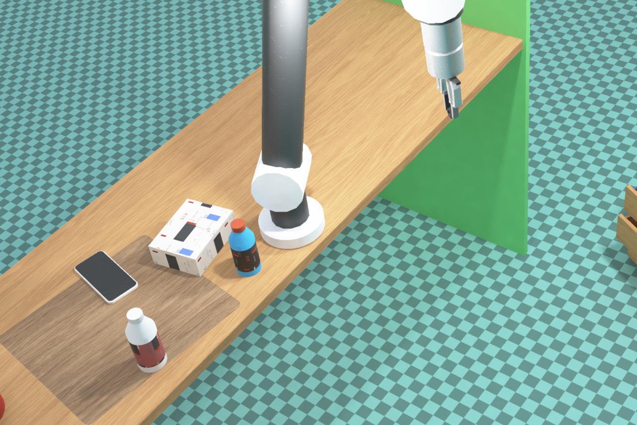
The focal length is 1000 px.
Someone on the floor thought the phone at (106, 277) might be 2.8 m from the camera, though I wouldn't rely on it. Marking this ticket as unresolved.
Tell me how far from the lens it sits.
2.14 m

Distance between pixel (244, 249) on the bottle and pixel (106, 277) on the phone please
0.33 m

